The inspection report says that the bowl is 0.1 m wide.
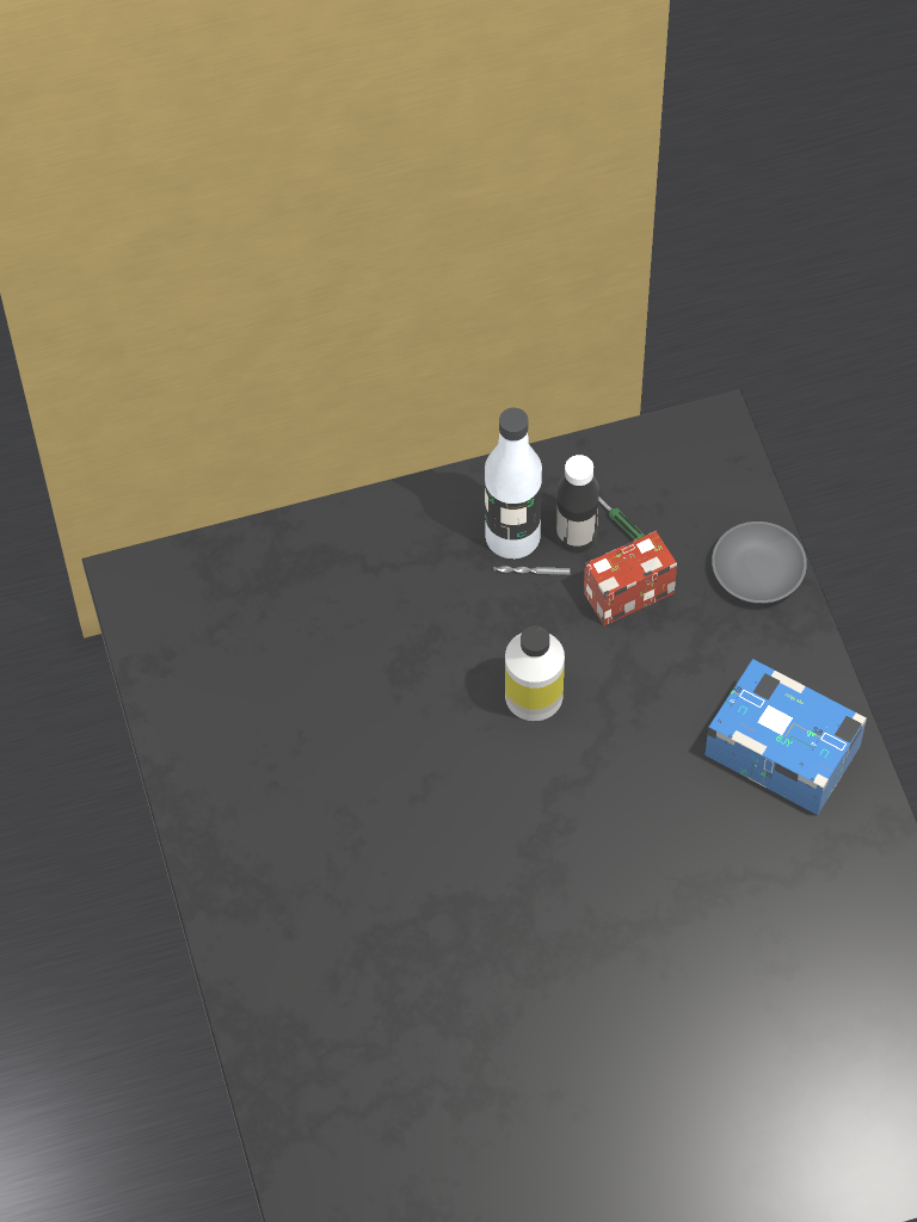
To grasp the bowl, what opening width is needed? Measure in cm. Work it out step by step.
True span ≈ 10.0 cm (from the question)
Answer: 10.0 cm
